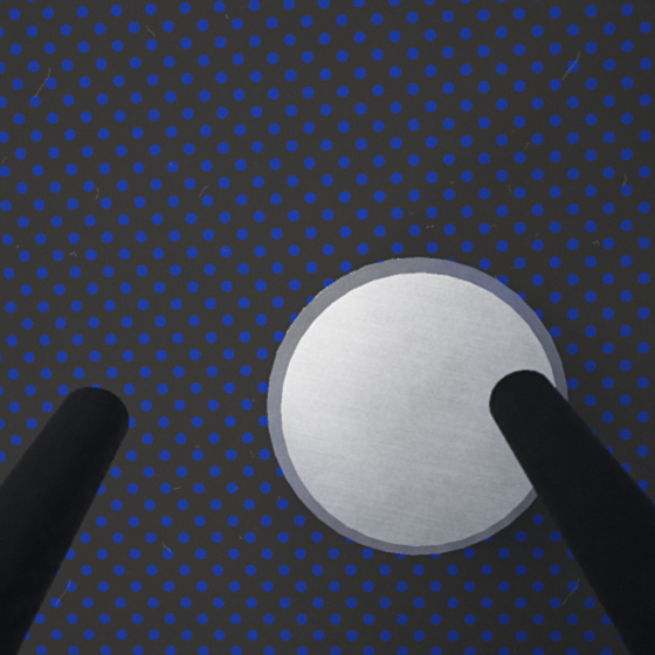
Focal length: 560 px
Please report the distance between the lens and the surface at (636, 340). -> 9.5 inches
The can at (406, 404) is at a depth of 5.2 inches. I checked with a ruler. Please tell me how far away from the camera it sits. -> 5.2 inches
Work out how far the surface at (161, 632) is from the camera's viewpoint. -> 9.8 inches
